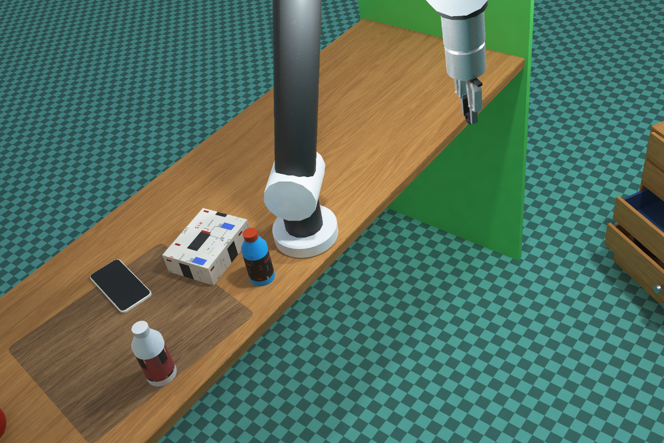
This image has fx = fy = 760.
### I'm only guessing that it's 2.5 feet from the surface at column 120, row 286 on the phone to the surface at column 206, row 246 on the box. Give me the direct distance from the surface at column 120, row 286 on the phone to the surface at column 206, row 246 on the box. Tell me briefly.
Around 0.7 feet.

